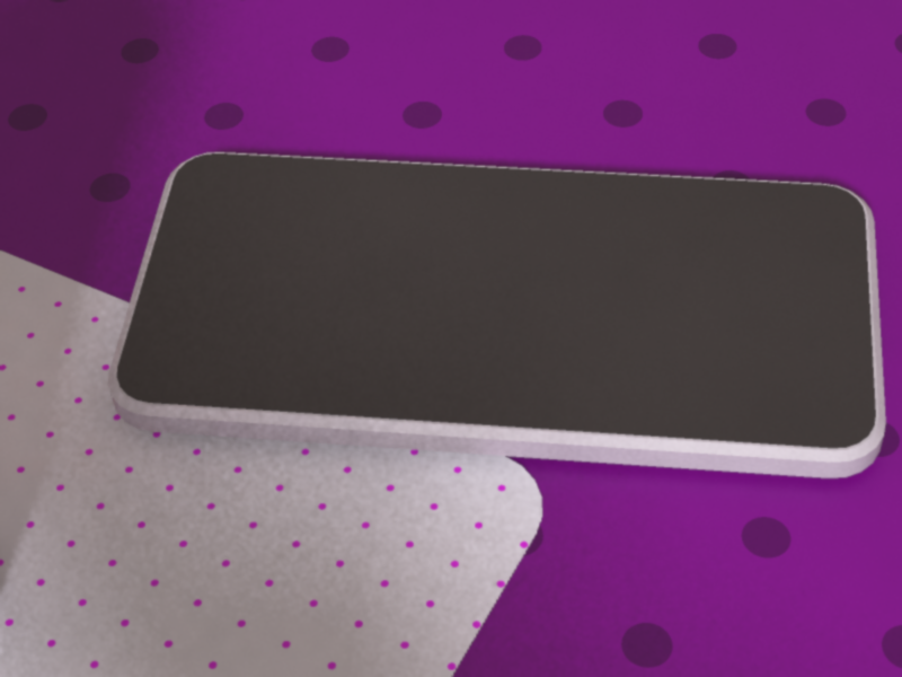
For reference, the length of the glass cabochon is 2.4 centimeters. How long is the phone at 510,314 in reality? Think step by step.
Depth ≈ 34.5 cm
Edges: (135, 283), (879, 334)
Span in pixels = √((879 − 135)² + (334 − 283)²) = 746 px
Focal length ≈ 1750 px
Actual span = depth × span in pixels / focal length = 34.5 × 746 / 1750 = 14.7 cm
